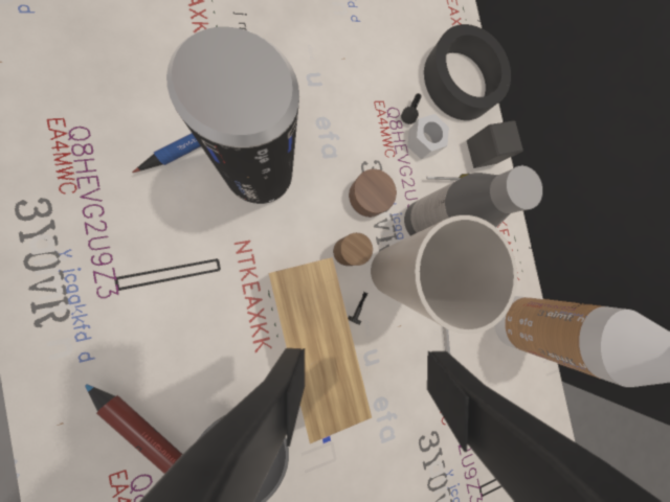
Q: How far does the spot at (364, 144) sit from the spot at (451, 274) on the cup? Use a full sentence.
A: The spot at (451, 274) on the cup and the spot at (364, 144) are 0.167 m apart.
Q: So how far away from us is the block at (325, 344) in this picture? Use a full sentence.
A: The depth of the block at (325, 344) is 0.199 m.
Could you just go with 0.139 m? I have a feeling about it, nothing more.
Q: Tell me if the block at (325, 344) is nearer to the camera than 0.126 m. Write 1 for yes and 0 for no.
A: 0
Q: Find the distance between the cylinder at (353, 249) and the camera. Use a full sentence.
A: Along the camera's viewing axis, the cylinder at (353, 249) is 0.218 m out.
